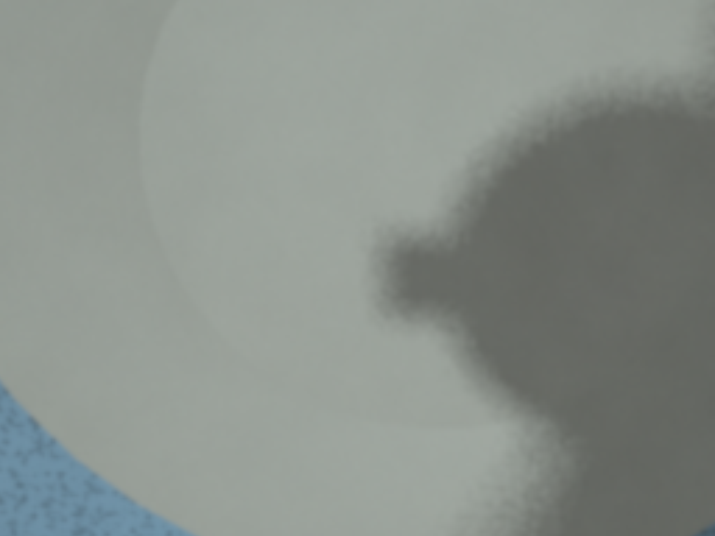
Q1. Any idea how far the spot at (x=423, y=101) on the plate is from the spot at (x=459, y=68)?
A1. approx. 1 cm

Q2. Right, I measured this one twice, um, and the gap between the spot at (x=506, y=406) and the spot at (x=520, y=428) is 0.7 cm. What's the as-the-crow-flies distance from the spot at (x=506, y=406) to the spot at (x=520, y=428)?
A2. 0.7 cm

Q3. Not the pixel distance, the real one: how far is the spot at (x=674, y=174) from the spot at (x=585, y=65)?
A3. approx. 3 cm

